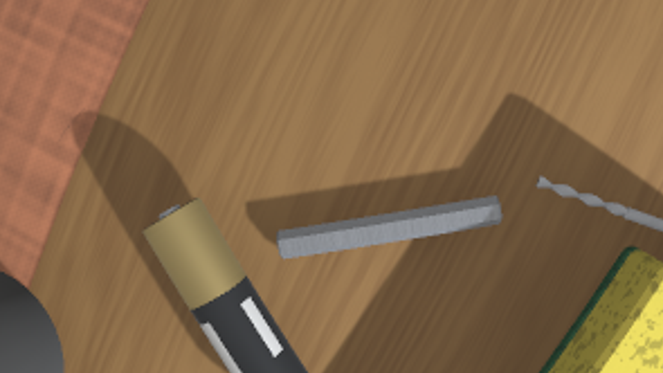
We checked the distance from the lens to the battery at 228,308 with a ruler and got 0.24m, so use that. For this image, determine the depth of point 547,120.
roughly 0.249m
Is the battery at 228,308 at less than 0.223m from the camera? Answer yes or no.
no
